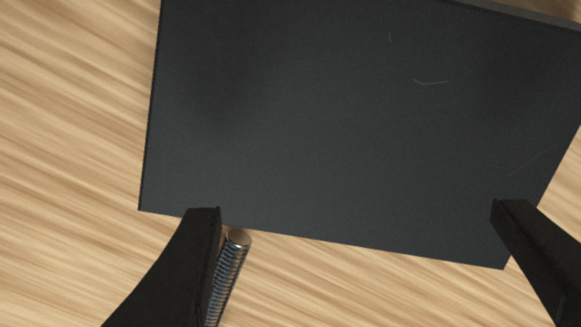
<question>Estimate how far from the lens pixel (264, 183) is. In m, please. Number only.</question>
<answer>0.12</answer>
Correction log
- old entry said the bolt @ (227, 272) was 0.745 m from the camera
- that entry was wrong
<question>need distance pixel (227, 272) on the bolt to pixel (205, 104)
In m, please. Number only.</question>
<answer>0.056</answer>
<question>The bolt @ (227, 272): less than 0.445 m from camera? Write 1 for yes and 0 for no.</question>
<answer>1</answer>
